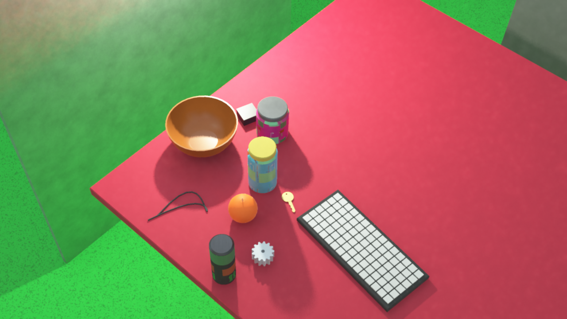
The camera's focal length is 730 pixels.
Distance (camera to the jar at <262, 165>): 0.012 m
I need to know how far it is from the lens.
About 1.67 m, going by the photo. Is 0.012 m a typo?

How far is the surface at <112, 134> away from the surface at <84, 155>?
0.11 m

